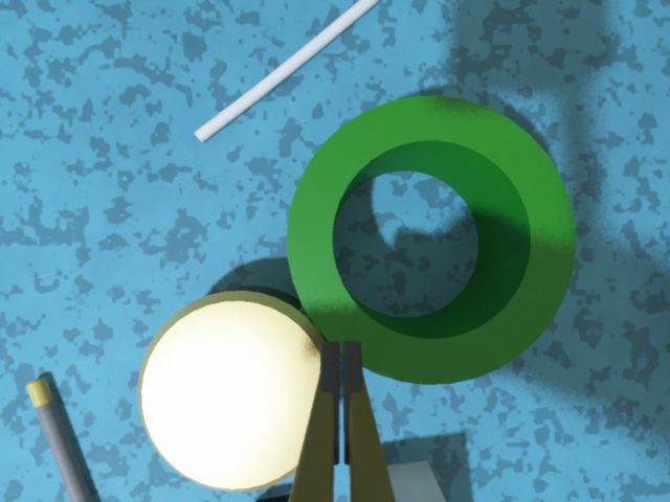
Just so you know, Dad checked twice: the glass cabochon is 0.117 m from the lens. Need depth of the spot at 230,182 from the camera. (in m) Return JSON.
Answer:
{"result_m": 0.182}
